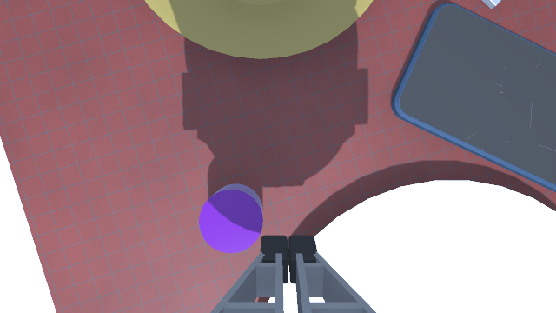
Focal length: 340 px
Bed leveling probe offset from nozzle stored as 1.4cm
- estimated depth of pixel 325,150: 19cm
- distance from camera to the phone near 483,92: 19cm
